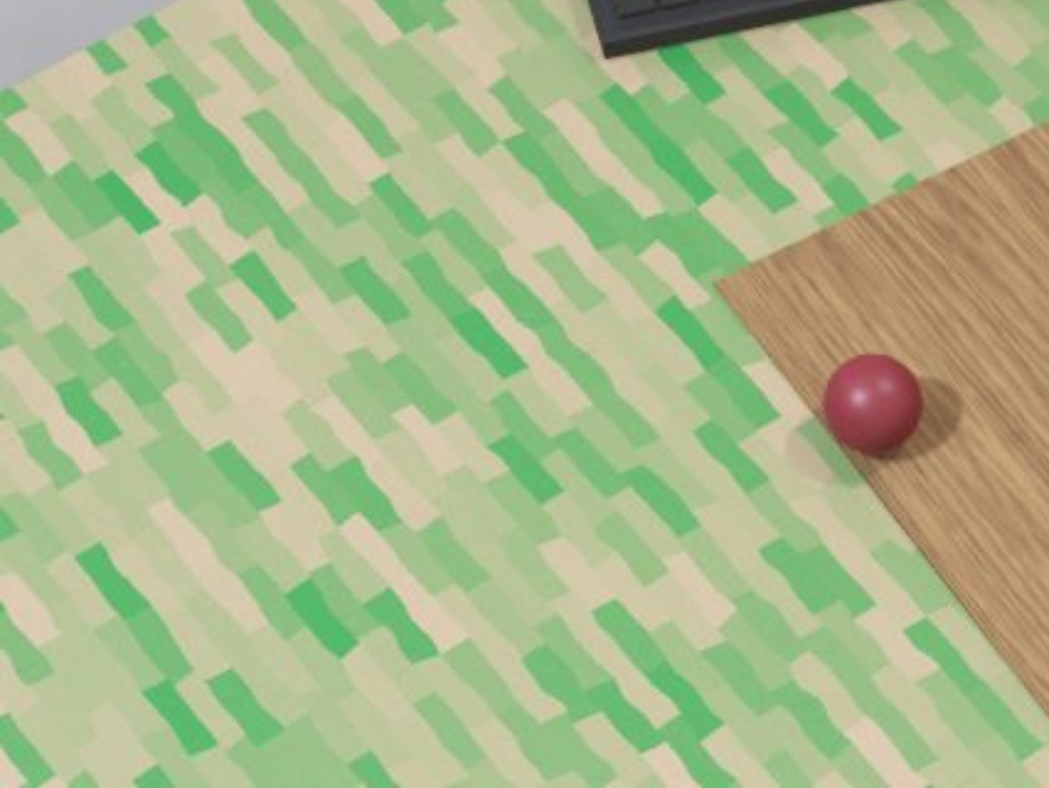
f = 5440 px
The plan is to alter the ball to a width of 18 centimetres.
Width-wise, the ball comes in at 4 centimetres.
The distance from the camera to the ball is 214 centimetres.
